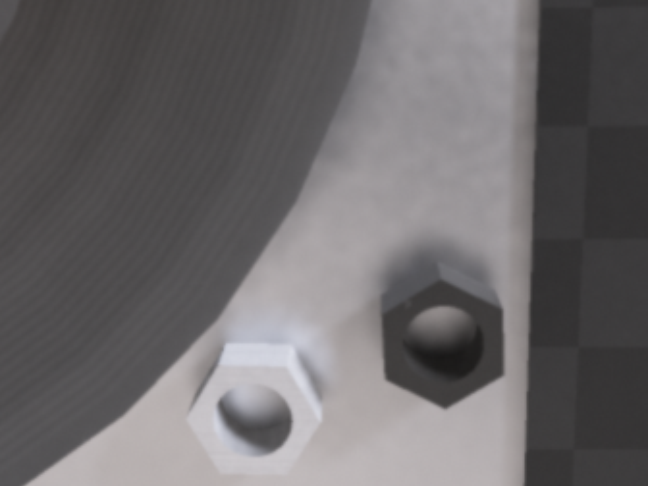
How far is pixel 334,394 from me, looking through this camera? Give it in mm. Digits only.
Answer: 151
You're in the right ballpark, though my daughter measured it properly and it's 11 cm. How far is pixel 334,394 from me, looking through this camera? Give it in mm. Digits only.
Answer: 110
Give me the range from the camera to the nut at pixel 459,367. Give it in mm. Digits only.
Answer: 105
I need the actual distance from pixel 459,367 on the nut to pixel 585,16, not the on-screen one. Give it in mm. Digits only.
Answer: 36
